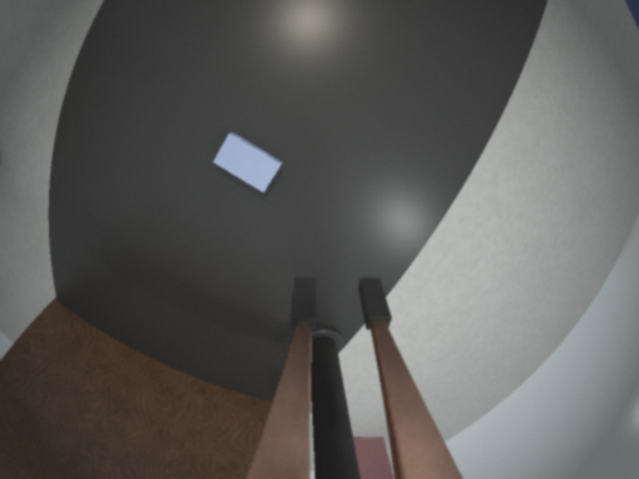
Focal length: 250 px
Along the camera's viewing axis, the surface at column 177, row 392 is 49 centimetres out.
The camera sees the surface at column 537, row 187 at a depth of 128.6 centimetres.
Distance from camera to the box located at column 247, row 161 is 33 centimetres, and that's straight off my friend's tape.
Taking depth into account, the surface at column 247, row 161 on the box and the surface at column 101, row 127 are 29.6 centimetres apart.
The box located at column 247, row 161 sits 33 centimetres from the camera.
